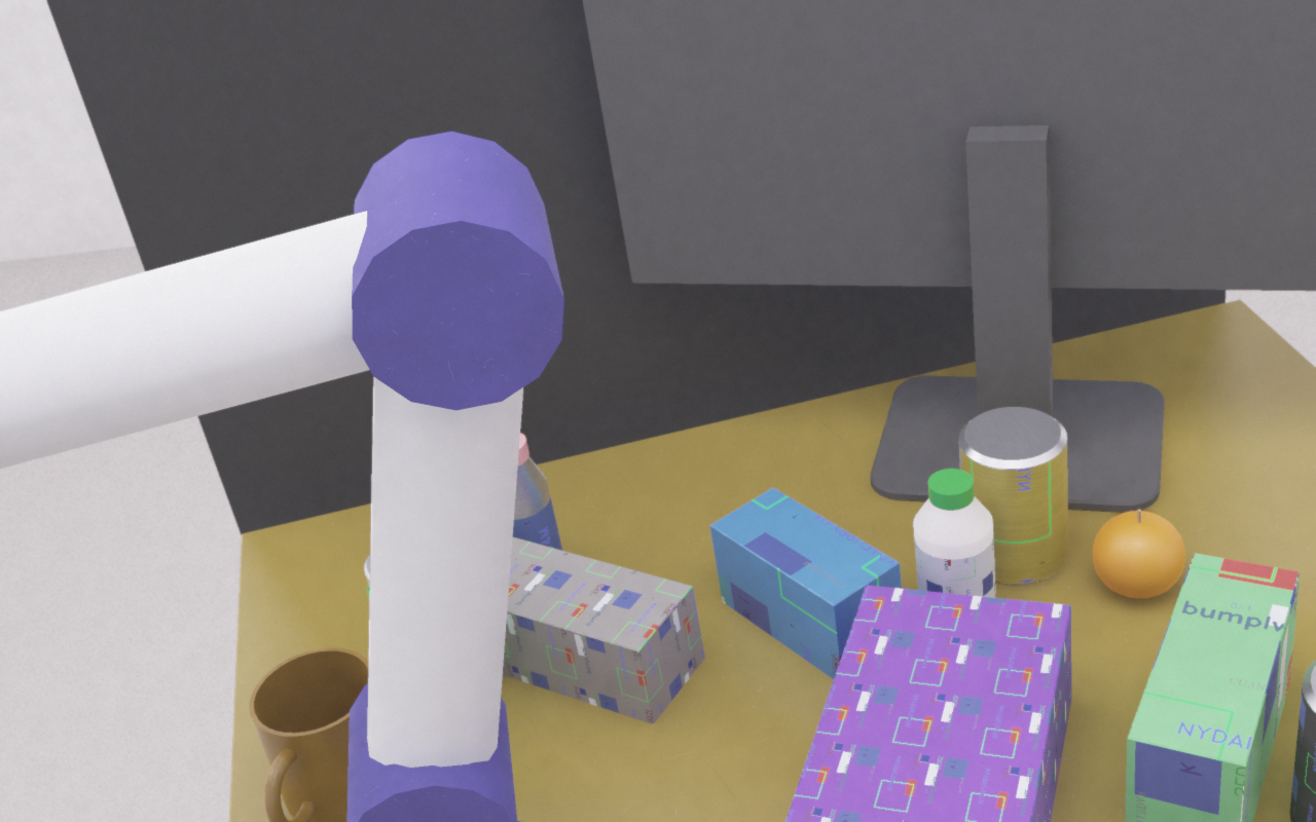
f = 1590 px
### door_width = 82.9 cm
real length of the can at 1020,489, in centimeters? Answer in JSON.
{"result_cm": 12.6}

